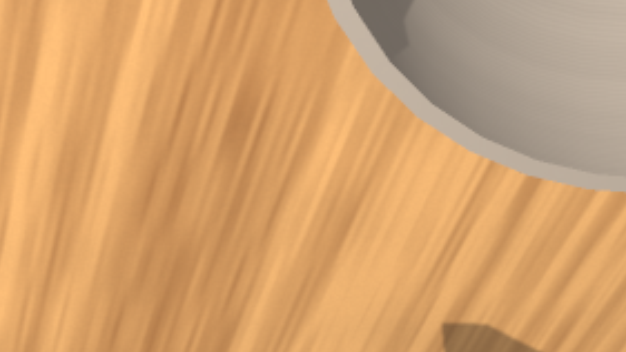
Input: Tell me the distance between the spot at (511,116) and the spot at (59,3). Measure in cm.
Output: 8
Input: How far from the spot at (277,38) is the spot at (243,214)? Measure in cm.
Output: 4.2
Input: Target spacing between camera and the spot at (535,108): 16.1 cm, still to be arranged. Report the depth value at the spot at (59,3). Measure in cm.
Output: 17.9
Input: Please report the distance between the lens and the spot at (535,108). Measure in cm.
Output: 16.9
